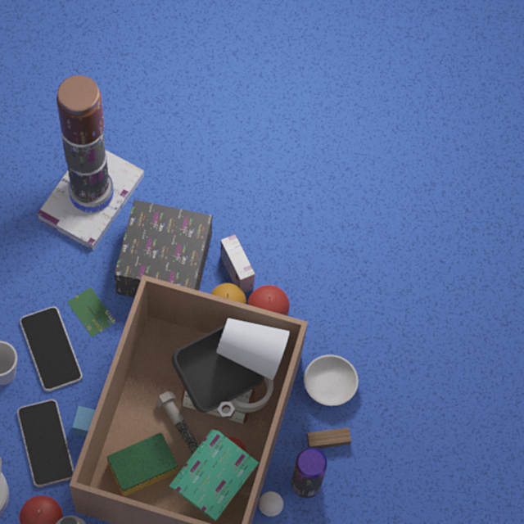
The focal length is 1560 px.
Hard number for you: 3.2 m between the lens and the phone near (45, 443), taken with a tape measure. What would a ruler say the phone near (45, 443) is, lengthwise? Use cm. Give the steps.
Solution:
Distance from the camera: about 320.0 cm, as given
Edges: (36, 404), (55, 483)
Apparent size = sqrt((55 - 36)^2 + (483 - 404)^2) = 81 px
Actual size = distance from the camera * apparent size / focal length = 320.0 * 81 / 1560 = 16.6 cm
